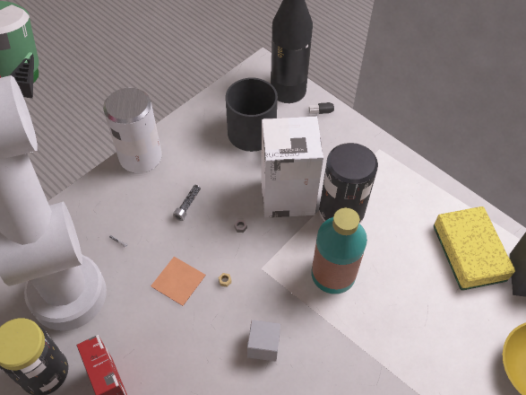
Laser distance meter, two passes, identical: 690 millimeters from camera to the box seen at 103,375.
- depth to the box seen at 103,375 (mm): 690
